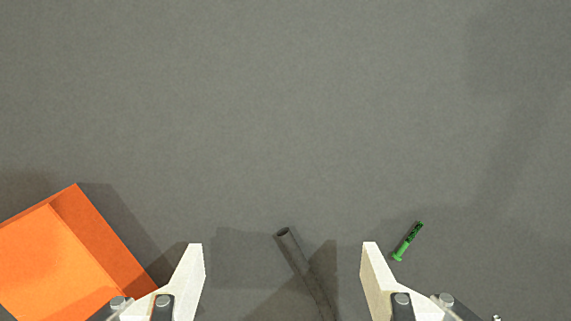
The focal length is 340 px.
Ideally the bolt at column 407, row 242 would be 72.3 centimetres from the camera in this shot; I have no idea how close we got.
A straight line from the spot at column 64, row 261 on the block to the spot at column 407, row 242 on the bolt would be 15.4 centimetres long.
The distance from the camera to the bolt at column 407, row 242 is 17.3 centimetres.
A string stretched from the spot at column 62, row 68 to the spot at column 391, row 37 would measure 13.6 centimetres.
